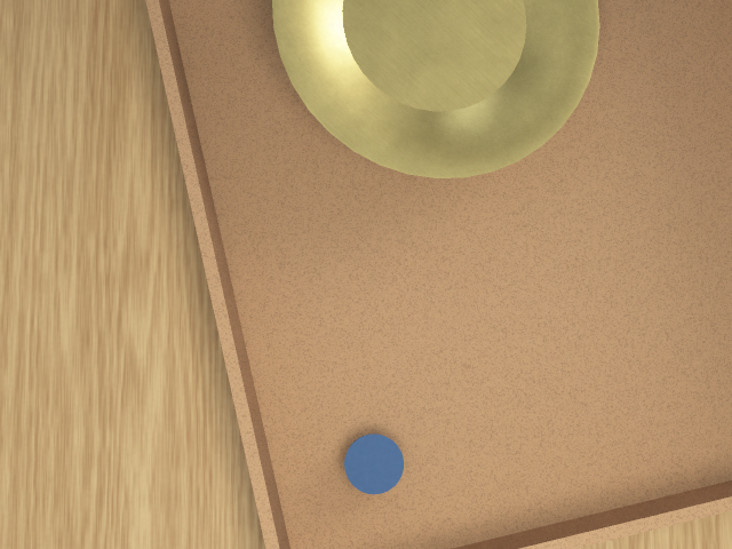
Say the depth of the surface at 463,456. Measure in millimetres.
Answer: 715 millimeters
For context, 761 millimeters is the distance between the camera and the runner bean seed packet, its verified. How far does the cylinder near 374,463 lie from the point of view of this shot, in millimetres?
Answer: 692 millimeters
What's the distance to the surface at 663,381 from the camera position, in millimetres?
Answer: 722 millimeters
